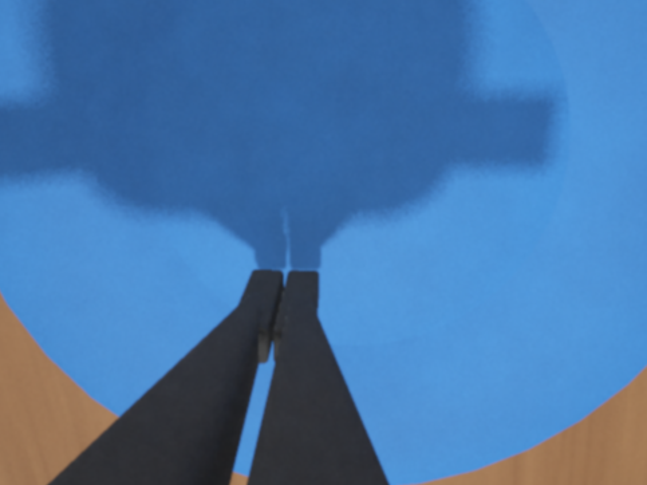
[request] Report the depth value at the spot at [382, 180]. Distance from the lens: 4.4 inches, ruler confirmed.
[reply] 4.4 inches
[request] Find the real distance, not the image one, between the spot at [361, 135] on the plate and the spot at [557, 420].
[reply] Roughly 3.3 inches
